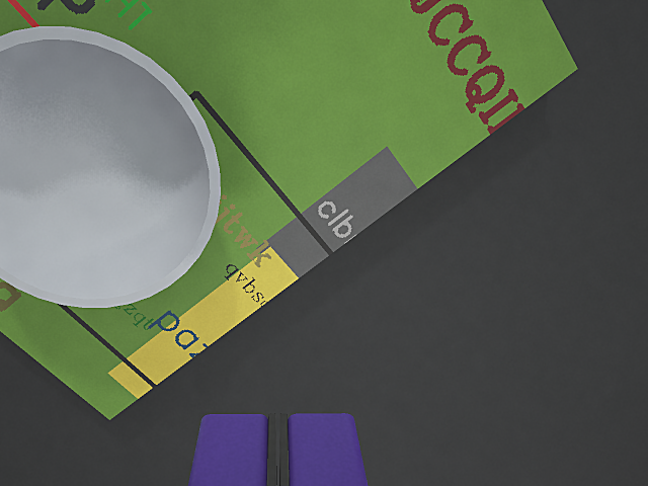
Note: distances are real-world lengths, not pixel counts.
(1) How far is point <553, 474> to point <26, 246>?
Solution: 245 mm
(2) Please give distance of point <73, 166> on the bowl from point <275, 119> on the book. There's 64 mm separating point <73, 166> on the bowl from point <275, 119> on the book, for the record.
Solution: 64 mm
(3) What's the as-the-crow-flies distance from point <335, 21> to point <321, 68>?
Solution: 13 mm
